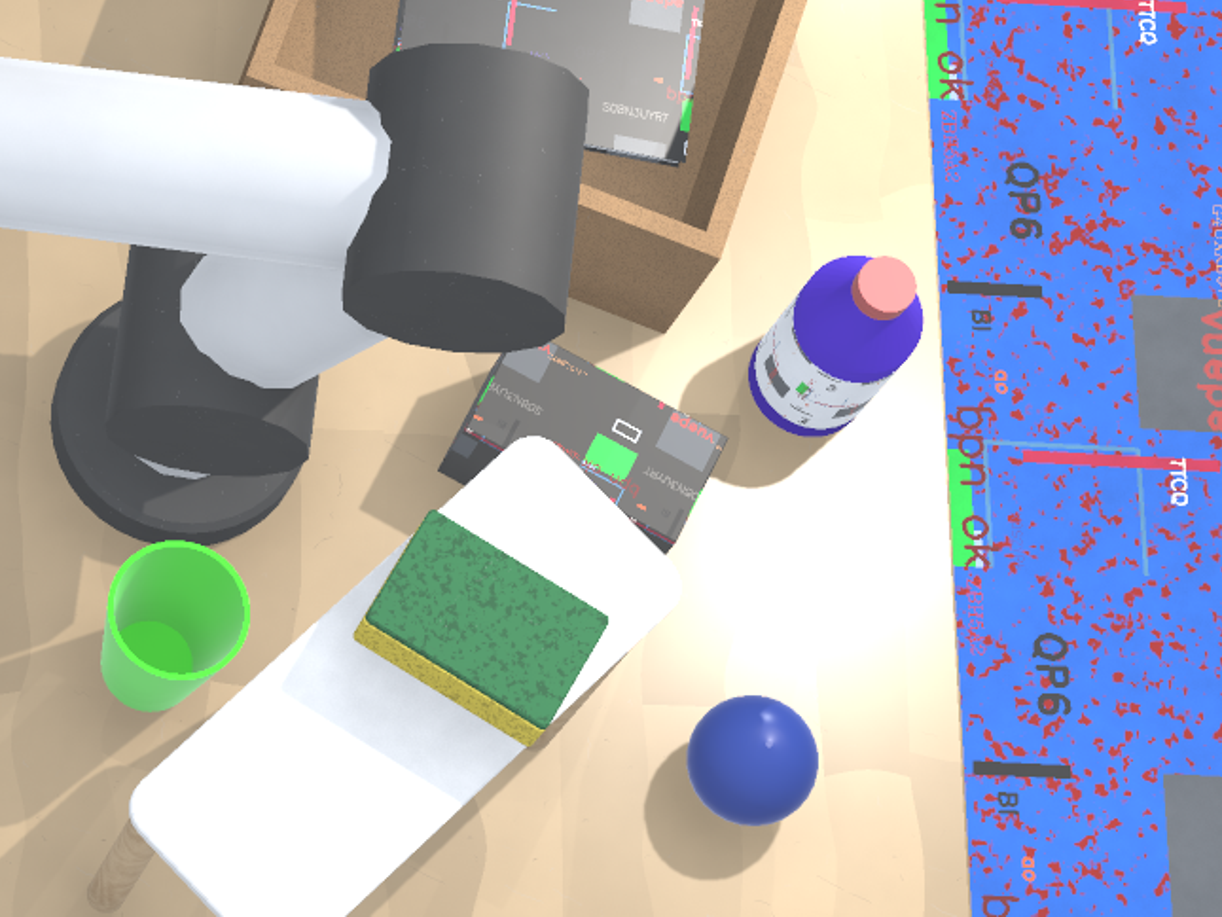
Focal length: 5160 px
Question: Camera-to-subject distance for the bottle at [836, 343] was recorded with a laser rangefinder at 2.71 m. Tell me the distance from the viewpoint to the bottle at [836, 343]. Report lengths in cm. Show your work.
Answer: Depth: about 271.0 cm (as stated)
There's nothing to calculate: the depth is 271.0 cm.
